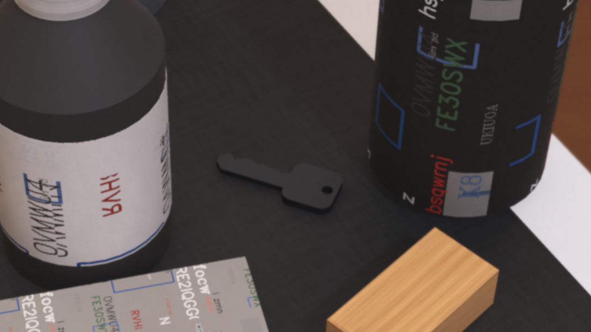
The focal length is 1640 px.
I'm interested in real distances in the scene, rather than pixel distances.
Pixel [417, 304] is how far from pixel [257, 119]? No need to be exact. 11 cm.
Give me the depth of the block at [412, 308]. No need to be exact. 52 cm.
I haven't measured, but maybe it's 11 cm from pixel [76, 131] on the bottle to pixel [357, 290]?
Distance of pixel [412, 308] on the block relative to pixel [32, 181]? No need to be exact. 12 cm.
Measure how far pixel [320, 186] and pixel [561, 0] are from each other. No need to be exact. 12 cm.
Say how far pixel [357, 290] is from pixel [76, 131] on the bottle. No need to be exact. 12 cm.
